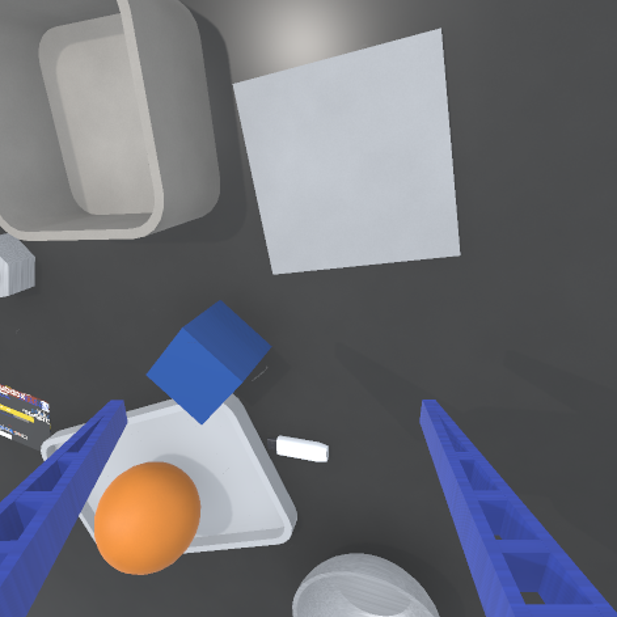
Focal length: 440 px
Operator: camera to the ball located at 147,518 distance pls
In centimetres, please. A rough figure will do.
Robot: I'd say 27 cm.
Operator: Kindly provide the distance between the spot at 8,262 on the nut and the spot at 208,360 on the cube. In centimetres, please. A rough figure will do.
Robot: I get 16 cm.
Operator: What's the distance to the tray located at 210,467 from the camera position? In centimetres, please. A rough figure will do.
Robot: I'd estimate 31 cm.
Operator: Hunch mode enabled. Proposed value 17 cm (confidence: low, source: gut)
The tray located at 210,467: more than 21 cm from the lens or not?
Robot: Yep
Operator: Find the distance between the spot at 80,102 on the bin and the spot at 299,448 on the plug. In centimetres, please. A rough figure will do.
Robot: That's roughly 24 cm.
